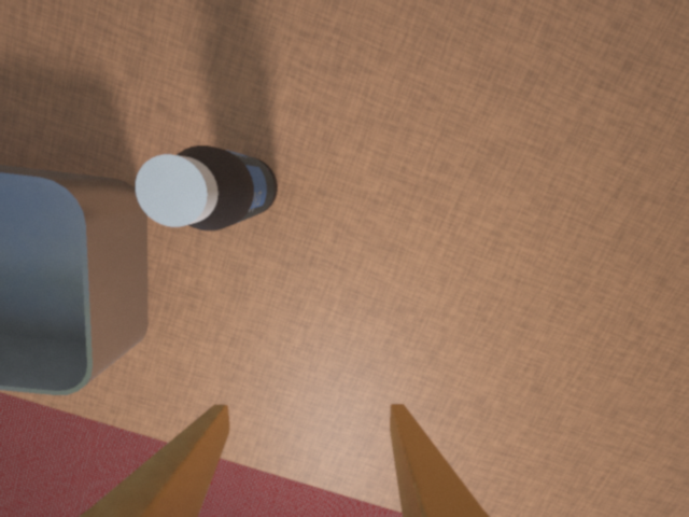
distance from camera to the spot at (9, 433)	47.1 inches
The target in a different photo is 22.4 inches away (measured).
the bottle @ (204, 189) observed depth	5.7 inches
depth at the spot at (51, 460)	48.1 inches
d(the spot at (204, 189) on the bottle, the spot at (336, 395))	9 inches
